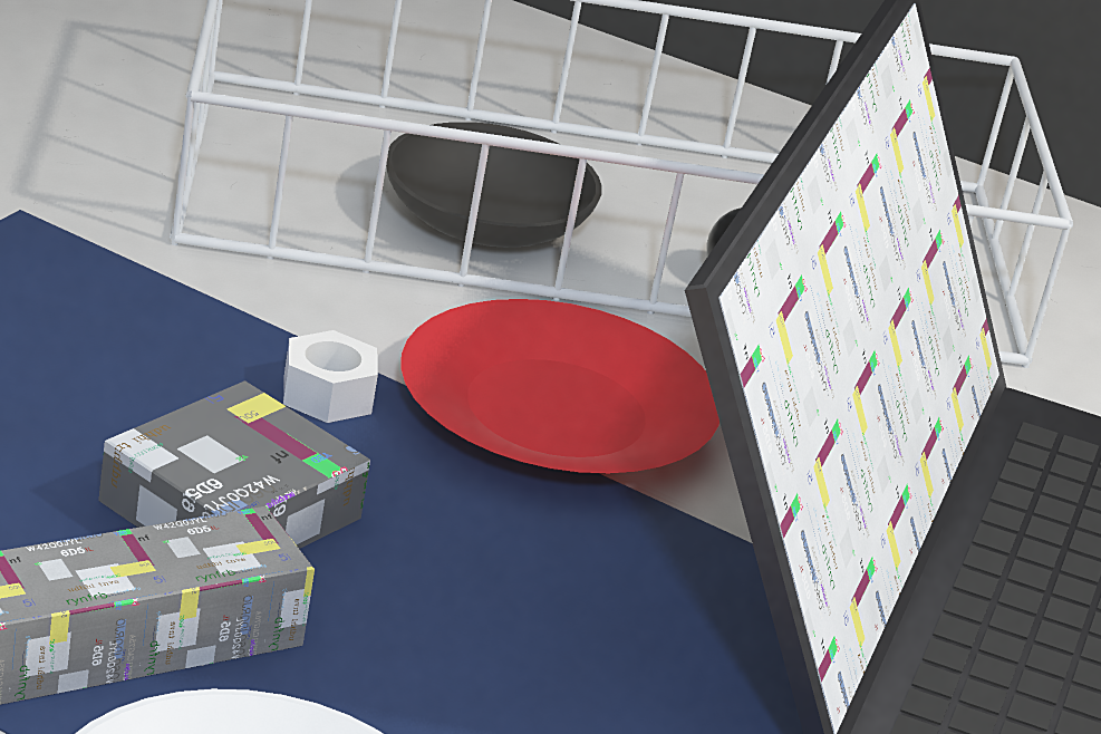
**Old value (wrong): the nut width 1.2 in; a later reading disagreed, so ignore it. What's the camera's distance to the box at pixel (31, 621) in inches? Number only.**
41.3

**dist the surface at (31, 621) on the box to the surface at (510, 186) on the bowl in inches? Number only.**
19.2

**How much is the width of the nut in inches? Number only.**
1.5

